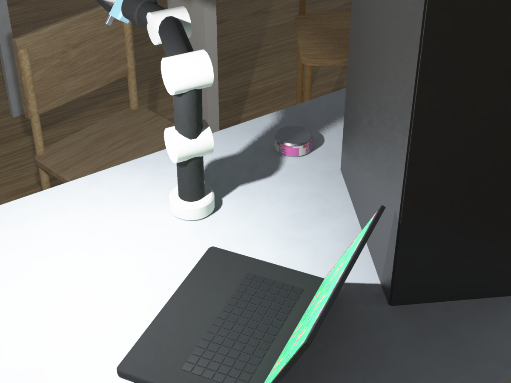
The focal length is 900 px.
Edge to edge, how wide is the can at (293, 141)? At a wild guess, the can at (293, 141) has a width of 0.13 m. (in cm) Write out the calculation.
Depth: about 199.1 cm
Opposite edges: (274, 141), (312, 141)
Size in the image = 312 - 274 = 38 px
True size = depth * size in the image / focal length = 199.1 * 38 / 900 = 8.4 cm
